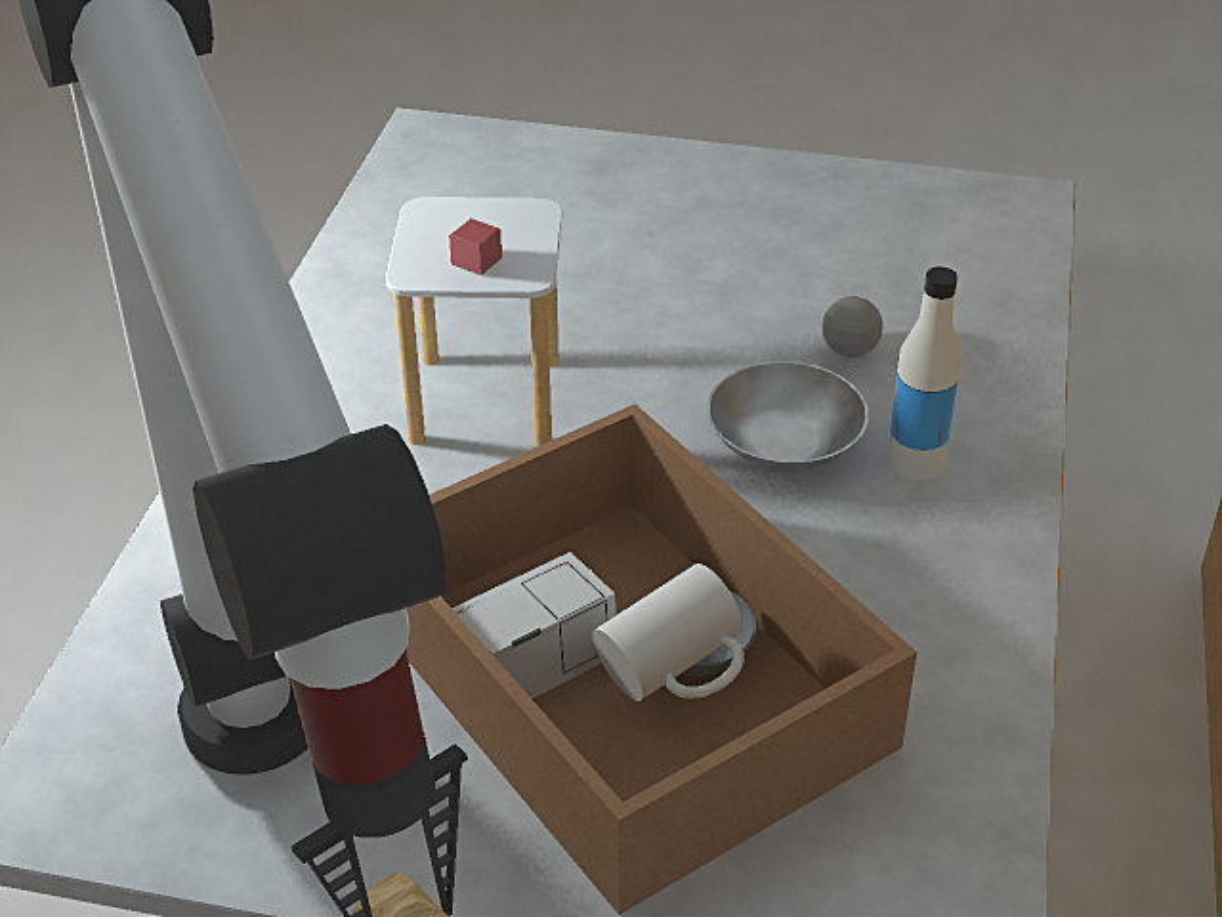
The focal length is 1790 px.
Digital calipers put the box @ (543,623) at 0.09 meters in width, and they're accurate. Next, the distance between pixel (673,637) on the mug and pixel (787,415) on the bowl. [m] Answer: 0.33
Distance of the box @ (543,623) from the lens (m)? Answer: 1.14
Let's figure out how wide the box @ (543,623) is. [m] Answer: 0.09
